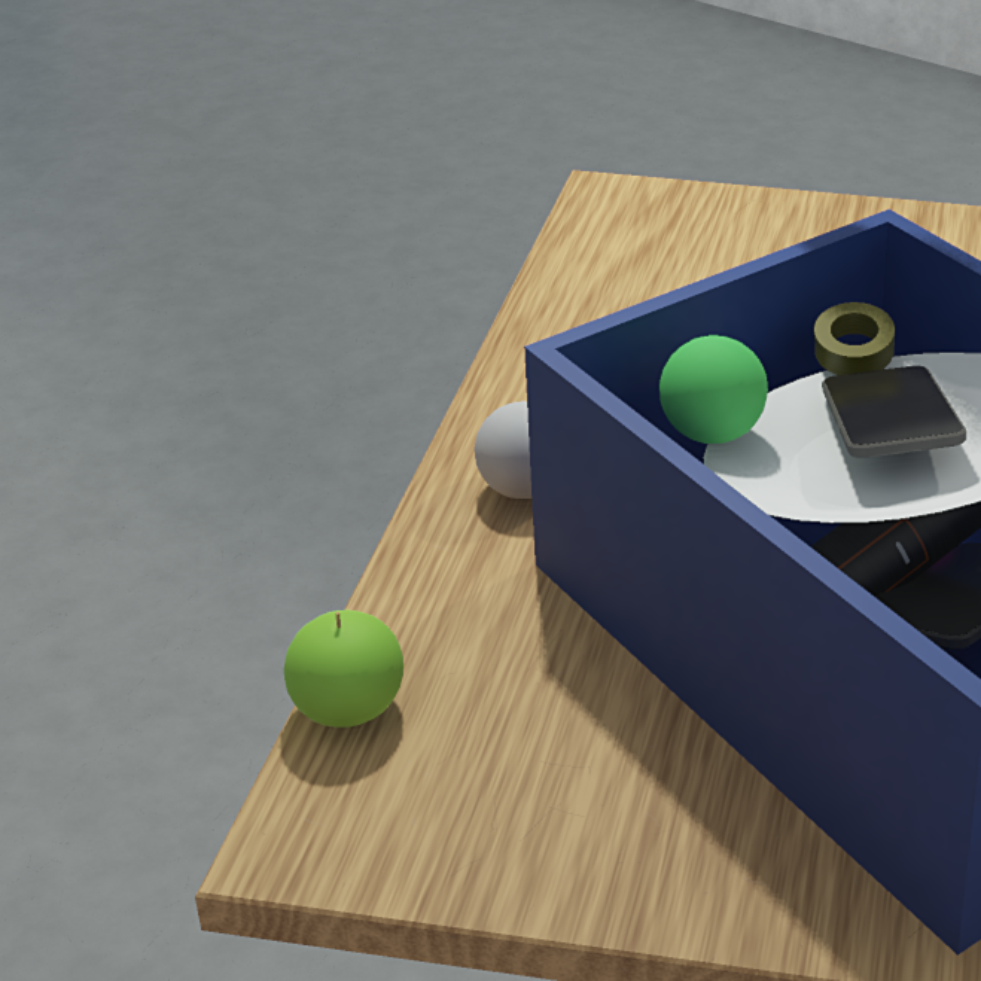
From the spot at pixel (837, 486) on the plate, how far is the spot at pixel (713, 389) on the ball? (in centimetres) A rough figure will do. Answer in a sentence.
The distance is about 9 centimeters.

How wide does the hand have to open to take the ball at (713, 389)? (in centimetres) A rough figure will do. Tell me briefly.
Approximately 6 centimeters.

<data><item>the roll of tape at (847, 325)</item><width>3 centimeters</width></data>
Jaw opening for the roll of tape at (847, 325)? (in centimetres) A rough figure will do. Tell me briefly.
3 centimeters wide.

